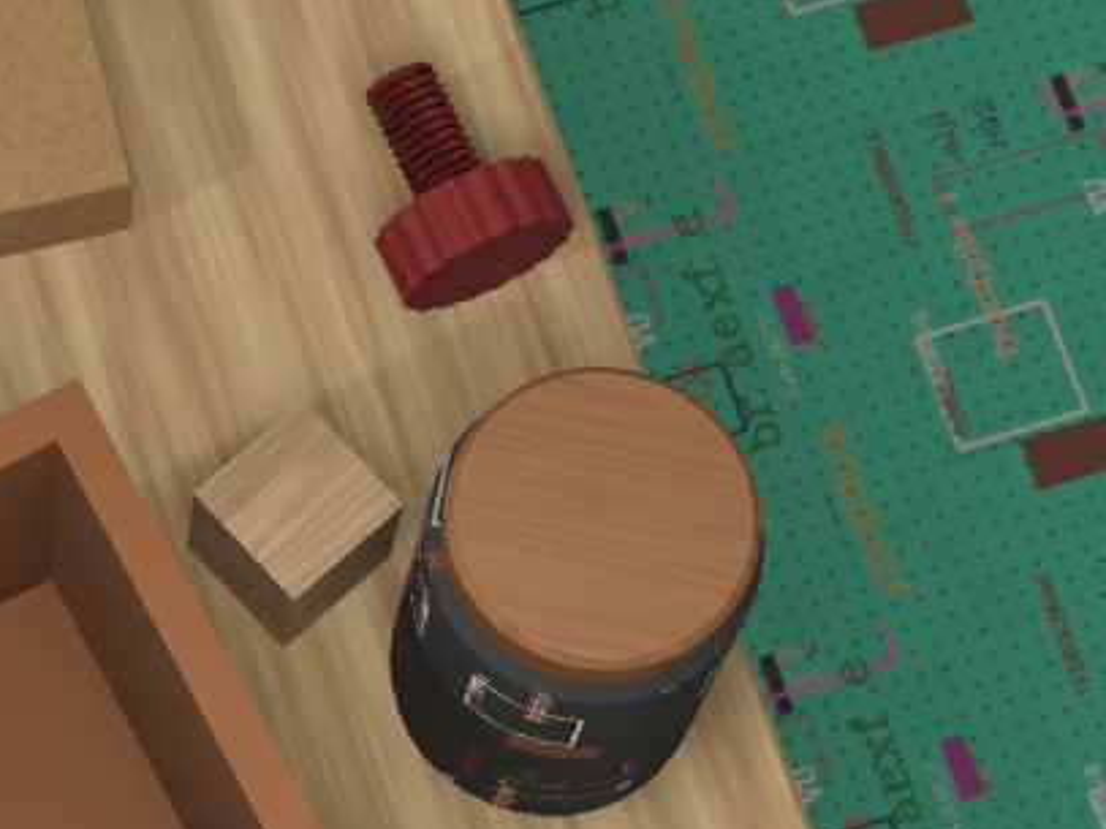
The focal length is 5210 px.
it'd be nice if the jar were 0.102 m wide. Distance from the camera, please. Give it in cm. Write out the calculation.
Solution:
Real size ≈ 7.5 cm
Opposite edges: (424, 517), (719, 664)
Size in the image = √((719 − 424)² + (664 − 517)²) = 330 px
Distance = focal length × real size / size in the image = 5210 × 7.5 / 330 = 118.4 cm
